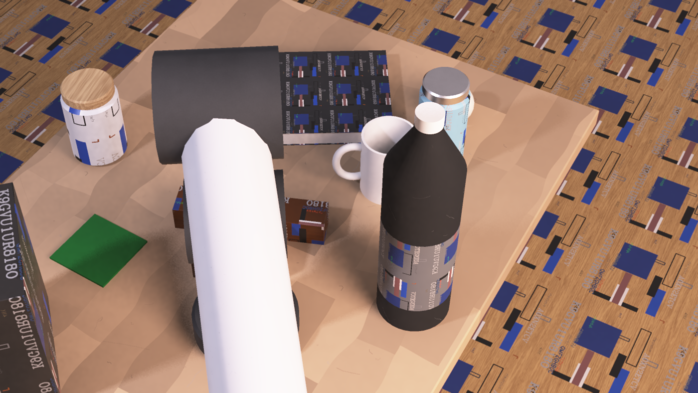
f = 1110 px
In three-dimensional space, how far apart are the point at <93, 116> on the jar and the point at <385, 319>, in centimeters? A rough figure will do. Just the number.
45
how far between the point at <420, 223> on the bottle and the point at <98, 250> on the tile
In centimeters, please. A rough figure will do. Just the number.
44
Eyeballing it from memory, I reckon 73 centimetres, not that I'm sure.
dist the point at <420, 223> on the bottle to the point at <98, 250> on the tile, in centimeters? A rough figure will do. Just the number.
44
